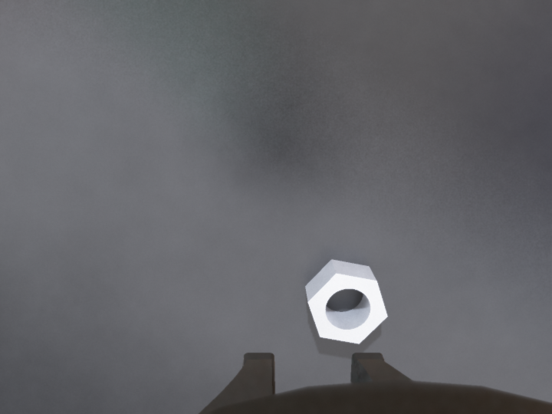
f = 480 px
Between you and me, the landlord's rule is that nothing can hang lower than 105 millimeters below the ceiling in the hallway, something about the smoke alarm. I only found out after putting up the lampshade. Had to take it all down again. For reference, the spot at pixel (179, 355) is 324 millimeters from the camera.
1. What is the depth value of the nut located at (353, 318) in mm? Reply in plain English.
The distance between the lens and the nut located at (353, 318) is 306 millimeters.
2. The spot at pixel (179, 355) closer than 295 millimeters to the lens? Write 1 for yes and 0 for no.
0
